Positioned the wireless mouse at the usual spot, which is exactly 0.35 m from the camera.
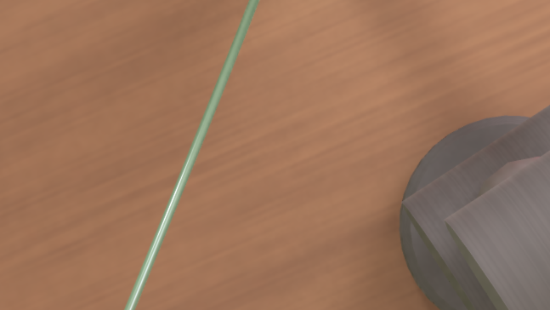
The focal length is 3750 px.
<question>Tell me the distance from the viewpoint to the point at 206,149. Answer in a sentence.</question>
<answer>Measured from the camera, the point at 206,149 is 1.79 m away.</answer>
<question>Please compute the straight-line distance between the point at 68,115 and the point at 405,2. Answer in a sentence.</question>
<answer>Measured in 3D, the distance from the point at 68,115 to the point at 405,2 is 0.17 m.</answer>
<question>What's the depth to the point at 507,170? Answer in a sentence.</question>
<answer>The range from the camera to the point at 507,170 is 1.58 m.</answer>
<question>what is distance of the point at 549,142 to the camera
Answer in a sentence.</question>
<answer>The point at 549,142 is at a depth of 1.61 m.</answer>
